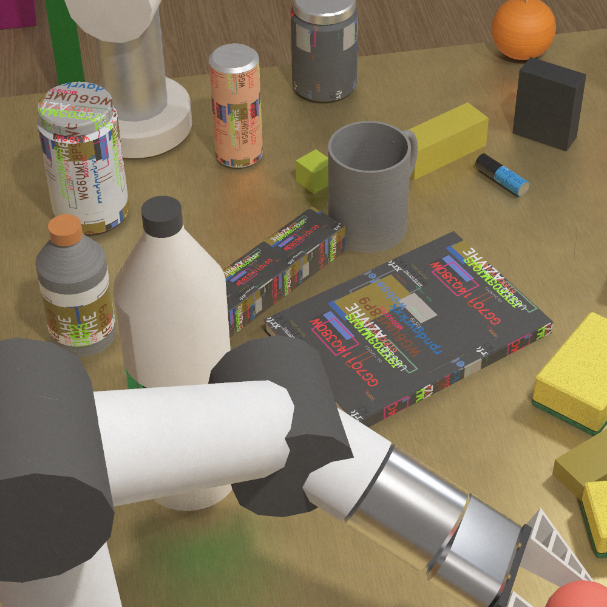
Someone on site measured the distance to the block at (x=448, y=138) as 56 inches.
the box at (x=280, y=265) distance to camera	51 inches
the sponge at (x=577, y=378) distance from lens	47 inches
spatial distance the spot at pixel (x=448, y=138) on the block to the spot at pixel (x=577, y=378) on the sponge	13 inches
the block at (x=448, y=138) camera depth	56 inches
